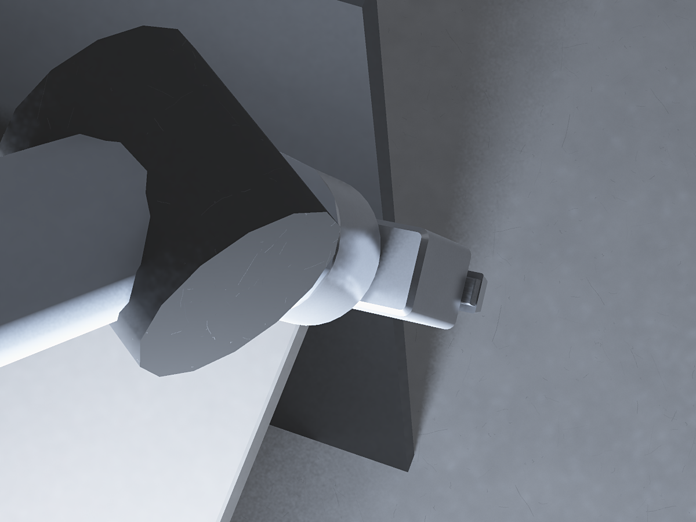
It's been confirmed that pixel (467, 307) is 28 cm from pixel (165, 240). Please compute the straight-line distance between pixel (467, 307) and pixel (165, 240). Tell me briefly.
A straight line from pixel (467, 307) to pixel (165, 240) would be 28 cm long.
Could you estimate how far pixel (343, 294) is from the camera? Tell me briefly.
In camera coordinates, pixel (343, 294) has a depth of 84.8 cm.
